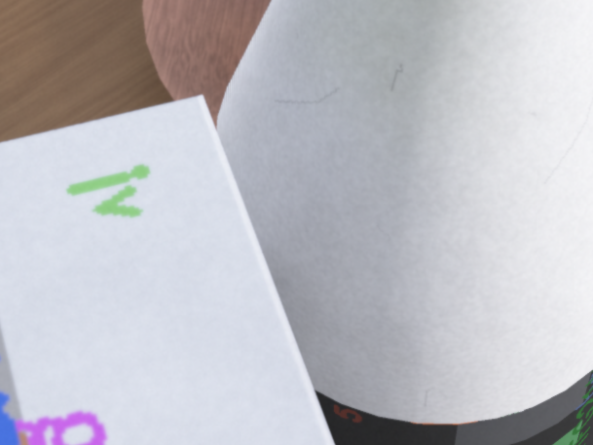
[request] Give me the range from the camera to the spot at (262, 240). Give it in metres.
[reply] 0.194 m
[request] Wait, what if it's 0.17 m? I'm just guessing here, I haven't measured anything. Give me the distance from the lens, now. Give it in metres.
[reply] 0.194 m
